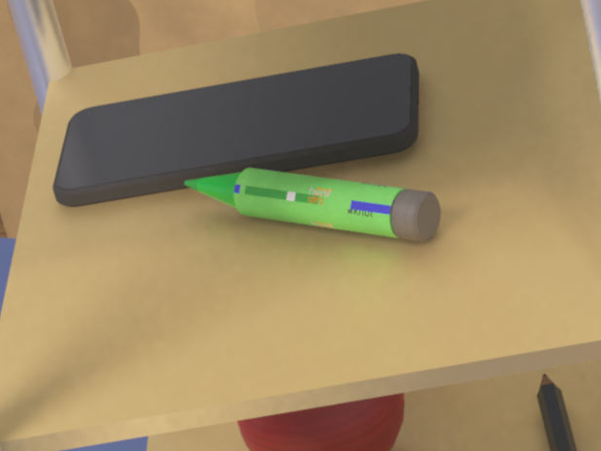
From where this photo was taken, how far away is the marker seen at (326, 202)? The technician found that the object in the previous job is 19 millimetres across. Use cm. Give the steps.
True span ~ 1.8 cm
Opposite edges: (308, 224), (315, 176)
Apparent span = sqrt((315 - 308)**2 + (224 - 176)**2) = 49 px
Focal length ~ 2780 px
Depth = focal length * true span / apparent span = 2780 * 1.8 / 49 = 102.1 cm
